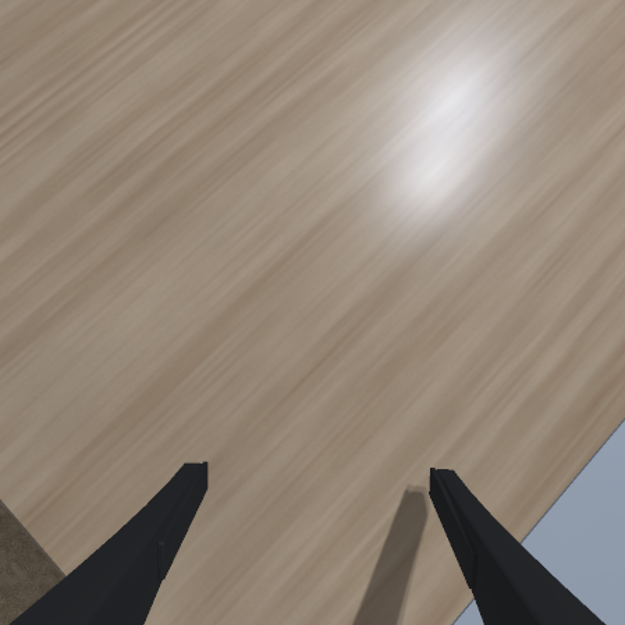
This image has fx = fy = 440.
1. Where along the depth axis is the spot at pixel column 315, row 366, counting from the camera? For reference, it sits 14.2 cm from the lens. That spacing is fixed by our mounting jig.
14.2 cm
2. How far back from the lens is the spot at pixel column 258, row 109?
approx. 15.3 cm
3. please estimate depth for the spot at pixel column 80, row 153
approx. 14.8 cm
